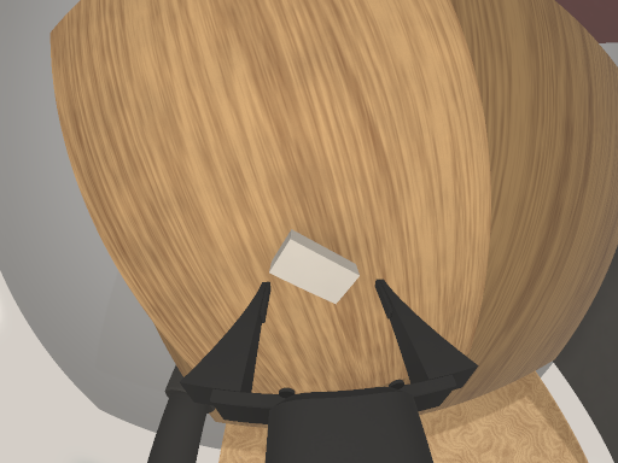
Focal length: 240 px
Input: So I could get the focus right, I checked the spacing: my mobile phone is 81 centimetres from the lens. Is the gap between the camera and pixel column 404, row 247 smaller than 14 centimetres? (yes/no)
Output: no
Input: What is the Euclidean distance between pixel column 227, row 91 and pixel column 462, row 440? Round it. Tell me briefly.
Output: About 79 centimetres, straight-line.
